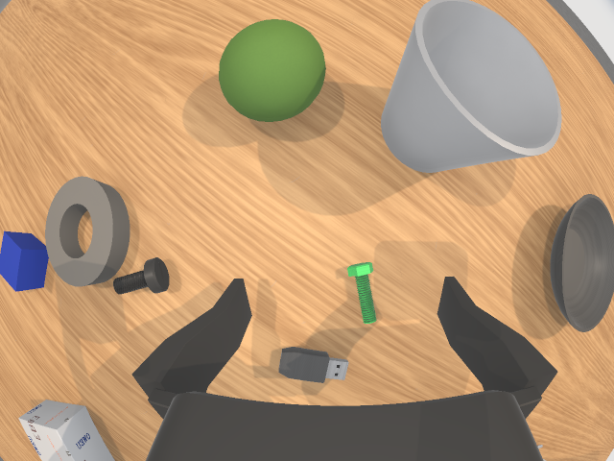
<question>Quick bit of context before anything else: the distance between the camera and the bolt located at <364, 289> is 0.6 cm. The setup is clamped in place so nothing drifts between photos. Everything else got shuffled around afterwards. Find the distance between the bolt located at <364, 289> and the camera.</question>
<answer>That 0.6 cm doesn't fit this picture. I'd estimate 14.5 cm.</answer>
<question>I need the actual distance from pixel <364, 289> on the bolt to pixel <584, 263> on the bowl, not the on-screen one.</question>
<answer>23.1 cm</answer>
